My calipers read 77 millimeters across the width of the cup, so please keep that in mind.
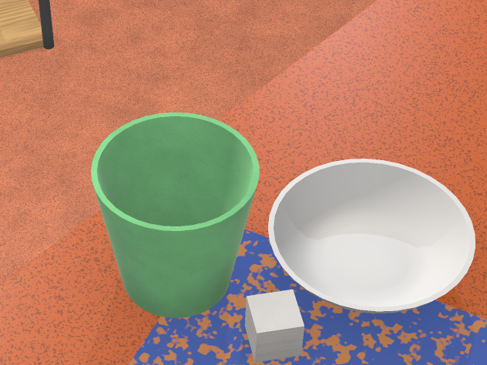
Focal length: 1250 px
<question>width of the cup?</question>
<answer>Edge to edge, the cup spans 77 millimeters.</answer>
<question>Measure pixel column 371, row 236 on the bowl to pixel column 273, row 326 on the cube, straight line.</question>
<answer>The 3D distance between pixel column 371, row 236 on the bowl and pixel column 273, row 326 on the cube comes to 103 millimeters.</answer>
